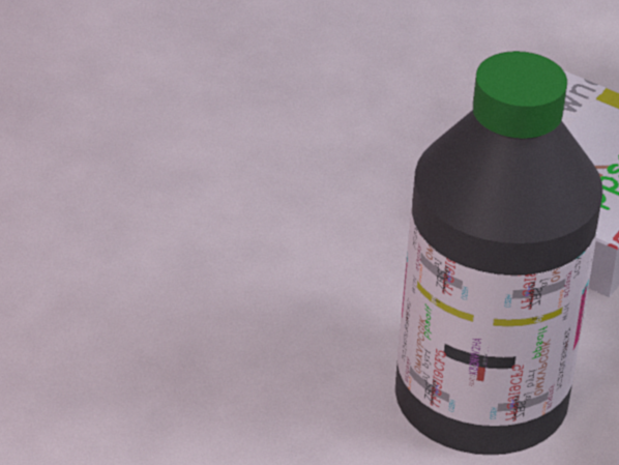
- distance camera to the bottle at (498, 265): 78.9 cm
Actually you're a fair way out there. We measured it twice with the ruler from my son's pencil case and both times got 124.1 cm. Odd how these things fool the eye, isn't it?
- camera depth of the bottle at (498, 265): 124.1 cm
